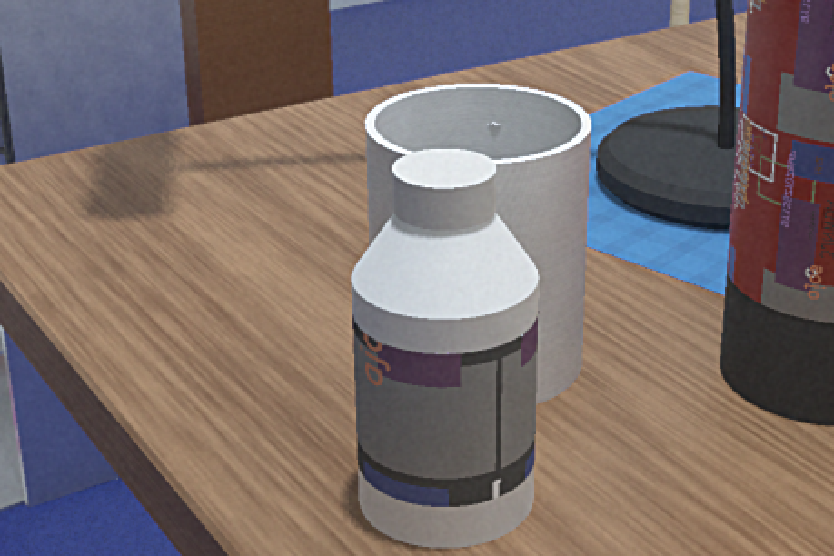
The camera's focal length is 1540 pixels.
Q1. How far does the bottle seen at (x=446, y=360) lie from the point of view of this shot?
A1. The camera is separated from the bottle seen at (x=446, y=360) by 438 mm.

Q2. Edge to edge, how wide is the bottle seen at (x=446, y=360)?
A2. Width-wise, the bottle seen at (x=446, y=360) comes in at 54 mm.

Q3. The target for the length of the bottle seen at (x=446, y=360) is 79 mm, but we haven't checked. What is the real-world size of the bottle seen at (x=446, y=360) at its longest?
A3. The true length of the bottle seen at (x=446, y=360), not its pixel size, is 120 mm.

